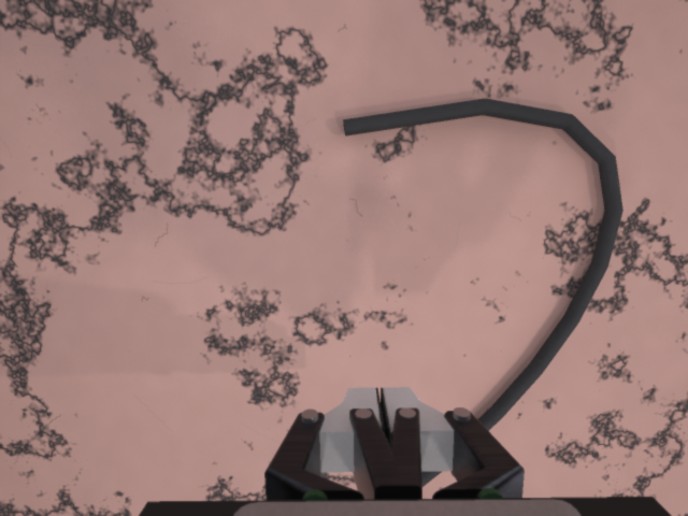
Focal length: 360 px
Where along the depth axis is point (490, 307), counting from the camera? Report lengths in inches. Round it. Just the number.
6

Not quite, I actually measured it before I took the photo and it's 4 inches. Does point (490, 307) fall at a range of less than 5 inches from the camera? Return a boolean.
true

